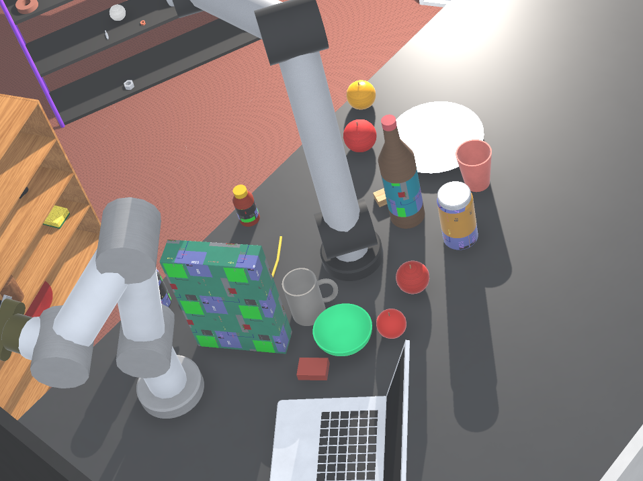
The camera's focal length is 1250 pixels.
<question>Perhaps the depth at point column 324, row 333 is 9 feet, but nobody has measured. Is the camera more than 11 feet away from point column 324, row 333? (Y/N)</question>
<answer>N</answer>
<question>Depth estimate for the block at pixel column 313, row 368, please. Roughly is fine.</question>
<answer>Around 8 feet</answer>
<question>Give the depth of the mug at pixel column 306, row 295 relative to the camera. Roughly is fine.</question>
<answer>Around 8 feet</answer>
